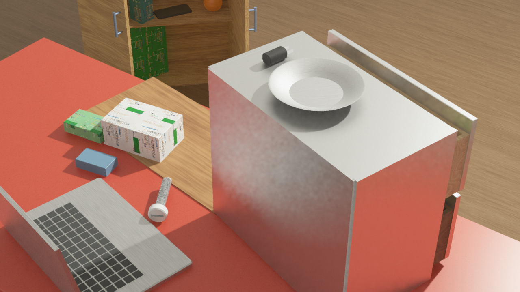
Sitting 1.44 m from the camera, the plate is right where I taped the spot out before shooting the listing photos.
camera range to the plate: 1.44 m
